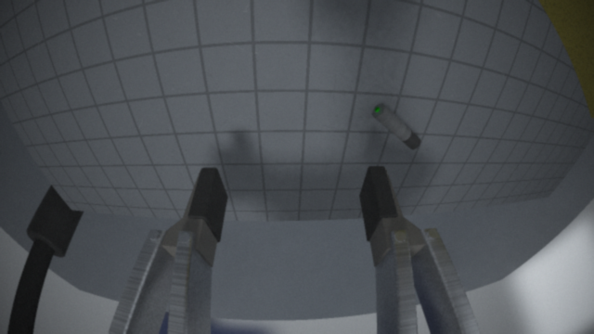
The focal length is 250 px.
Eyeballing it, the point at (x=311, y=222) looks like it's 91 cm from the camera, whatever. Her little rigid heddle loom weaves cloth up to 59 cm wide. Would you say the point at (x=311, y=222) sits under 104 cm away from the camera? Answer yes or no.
no
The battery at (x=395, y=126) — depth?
roughly 15 cm
